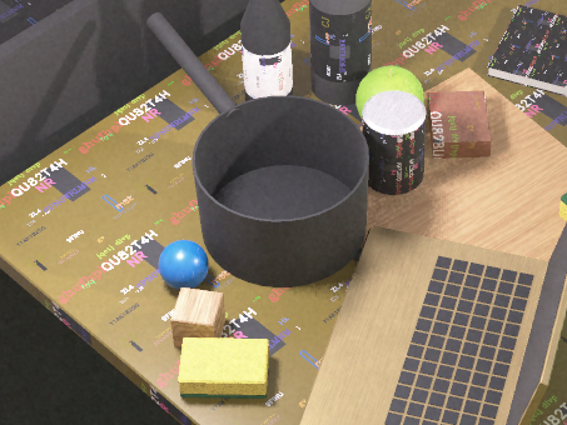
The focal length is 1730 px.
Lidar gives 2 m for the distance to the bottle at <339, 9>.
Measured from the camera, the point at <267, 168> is 2.04 m away.
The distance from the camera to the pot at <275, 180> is 2.03 m.
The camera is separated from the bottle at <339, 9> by 2 m.
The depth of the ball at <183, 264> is 1.88 m.
